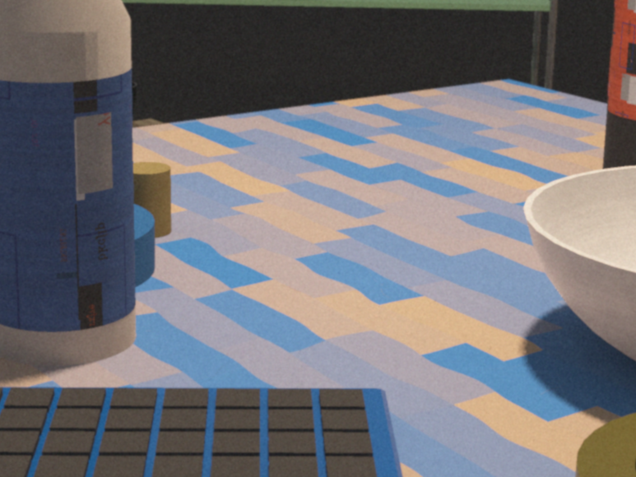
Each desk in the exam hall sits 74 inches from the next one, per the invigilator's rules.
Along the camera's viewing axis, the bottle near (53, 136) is 22.6 inches out.
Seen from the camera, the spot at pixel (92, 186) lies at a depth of 23.1 inches.
